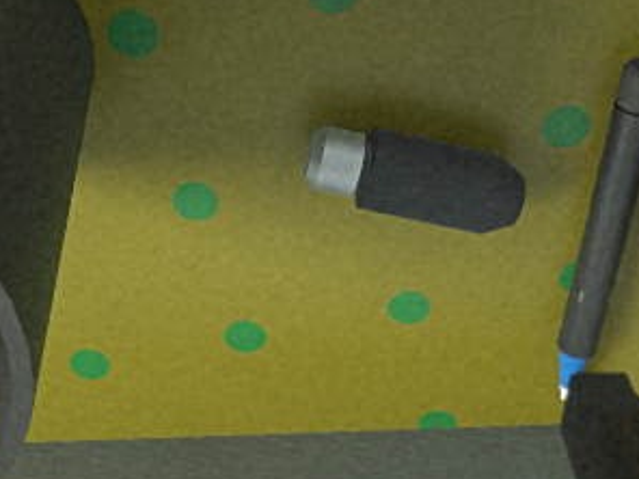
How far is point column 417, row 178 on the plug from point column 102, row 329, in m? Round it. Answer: 0.11 metres
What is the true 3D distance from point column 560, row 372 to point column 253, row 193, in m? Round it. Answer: 0.11 metres
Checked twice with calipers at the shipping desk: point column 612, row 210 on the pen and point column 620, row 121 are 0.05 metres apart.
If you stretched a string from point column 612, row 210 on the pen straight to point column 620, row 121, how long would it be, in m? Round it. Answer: 0.05 metres
